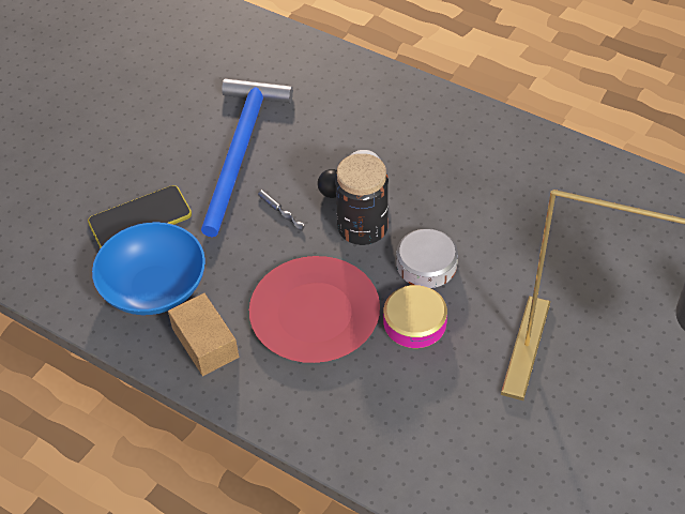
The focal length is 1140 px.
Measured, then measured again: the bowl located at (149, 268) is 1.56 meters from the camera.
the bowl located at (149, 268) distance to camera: 1.56 meters
